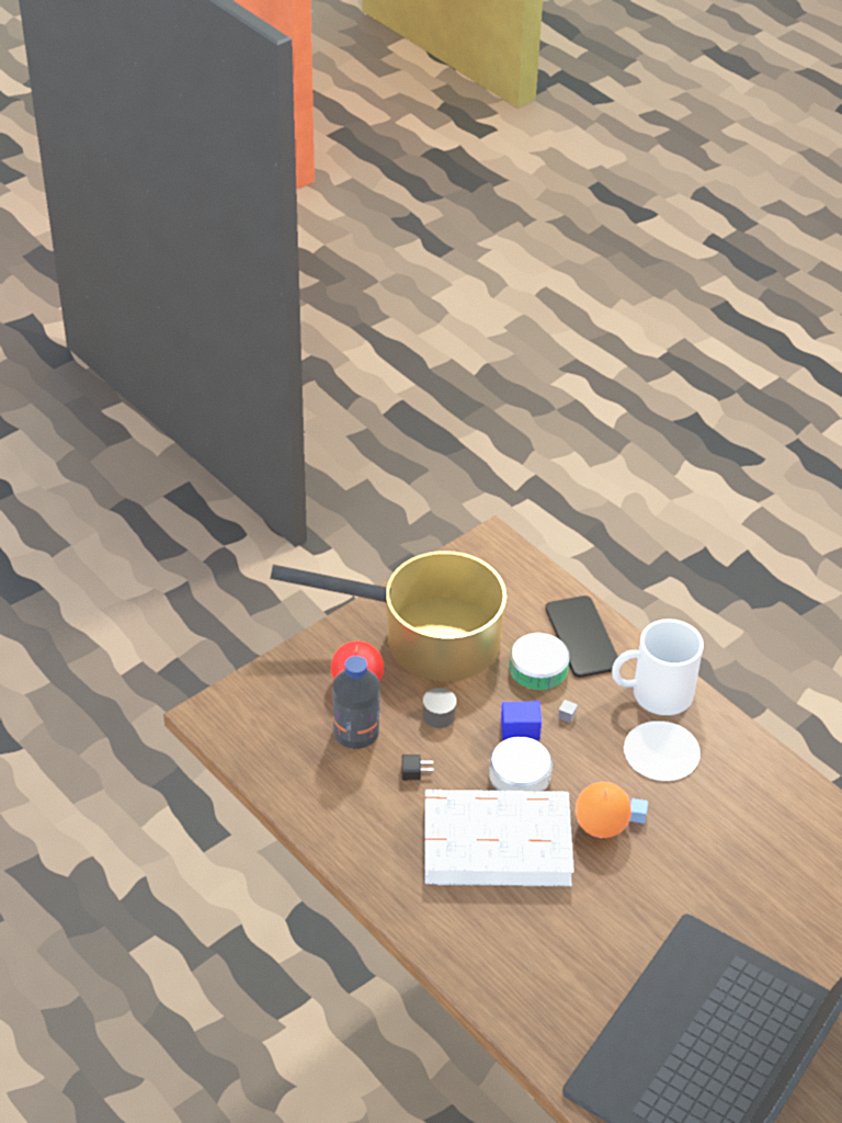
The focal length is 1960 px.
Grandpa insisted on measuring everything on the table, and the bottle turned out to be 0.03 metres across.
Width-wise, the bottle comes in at 0.03 metres.
